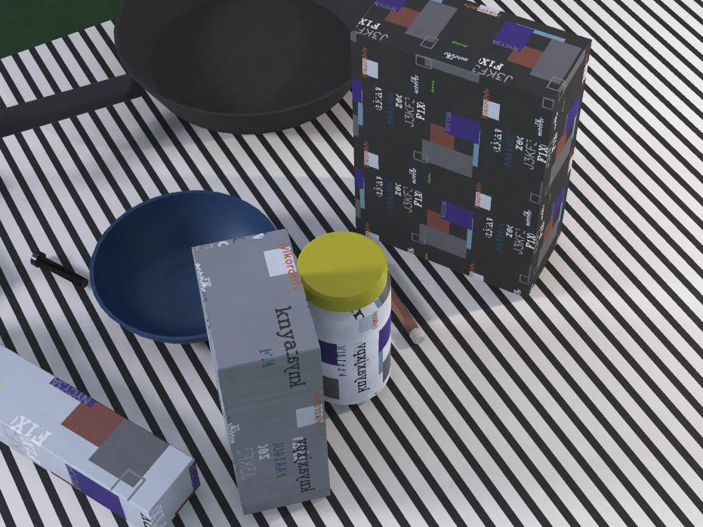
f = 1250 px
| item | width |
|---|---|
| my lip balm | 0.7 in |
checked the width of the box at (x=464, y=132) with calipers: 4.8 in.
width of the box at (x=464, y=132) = 4.8 in
